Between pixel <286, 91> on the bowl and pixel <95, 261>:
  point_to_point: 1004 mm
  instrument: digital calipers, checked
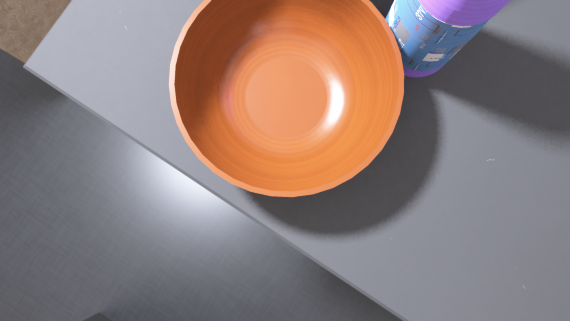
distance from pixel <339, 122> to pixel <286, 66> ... 58 mm.
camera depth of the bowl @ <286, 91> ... 396 mm.
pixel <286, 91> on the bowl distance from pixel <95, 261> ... 1004 mm.
